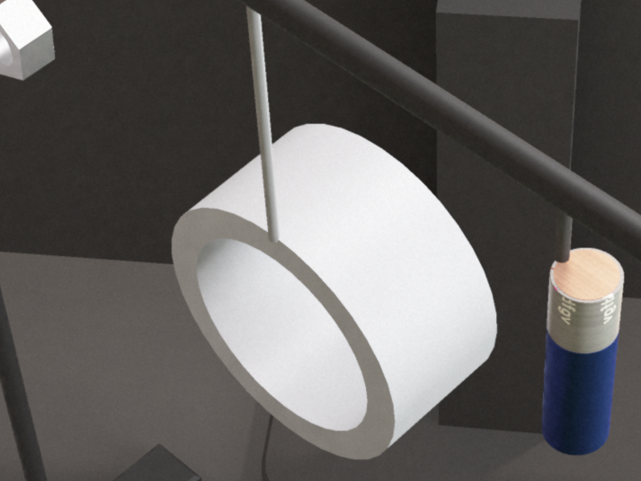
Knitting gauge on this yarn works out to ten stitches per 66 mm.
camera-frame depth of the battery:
565 mm
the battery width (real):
18 mm
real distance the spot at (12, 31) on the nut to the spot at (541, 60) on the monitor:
264 mm
